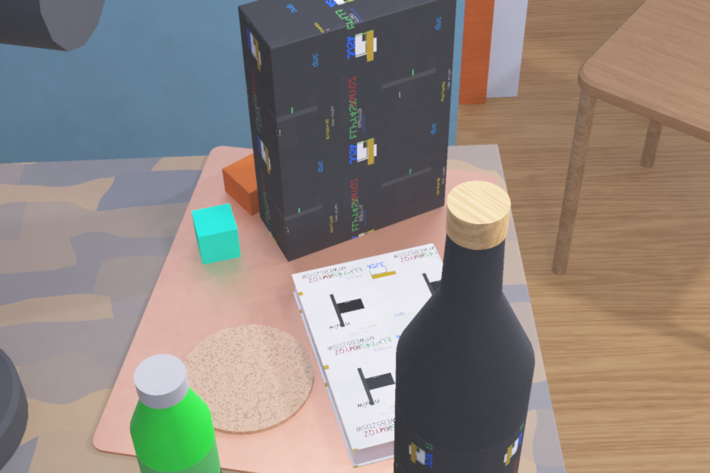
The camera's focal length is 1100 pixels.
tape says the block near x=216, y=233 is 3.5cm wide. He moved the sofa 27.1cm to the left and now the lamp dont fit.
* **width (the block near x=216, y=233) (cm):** 3.5
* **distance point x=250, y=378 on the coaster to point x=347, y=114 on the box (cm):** 21.8
